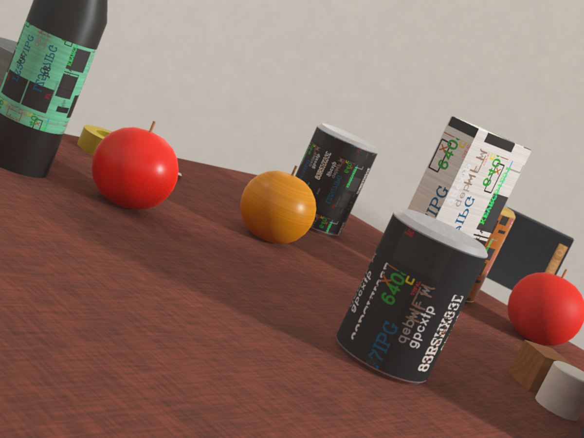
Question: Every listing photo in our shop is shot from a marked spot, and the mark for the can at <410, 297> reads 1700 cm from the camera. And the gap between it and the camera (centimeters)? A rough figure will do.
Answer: I think there's been a mix-up: it looks like 66 cm, not 1700 cm.

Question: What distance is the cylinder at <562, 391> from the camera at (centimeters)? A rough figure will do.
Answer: 77 cm

